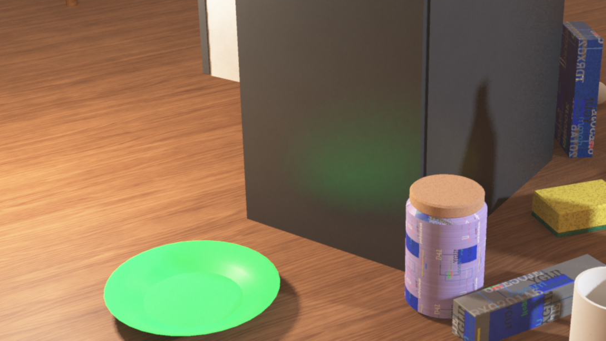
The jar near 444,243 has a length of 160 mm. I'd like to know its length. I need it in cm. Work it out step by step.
True size = 16.0 cm (as stated)
So the length is 16.0 cm.
